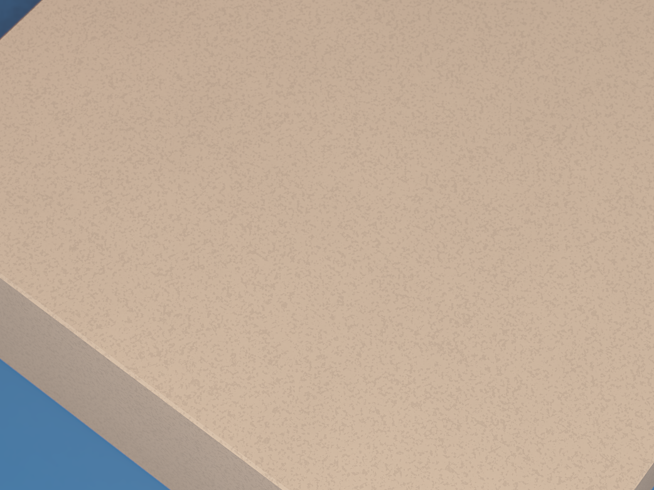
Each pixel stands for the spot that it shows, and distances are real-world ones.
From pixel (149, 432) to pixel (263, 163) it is 7.5cm.
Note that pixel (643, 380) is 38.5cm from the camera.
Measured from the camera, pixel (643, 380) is 38.5cm away.
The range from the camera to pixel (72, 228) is 40.3cm.
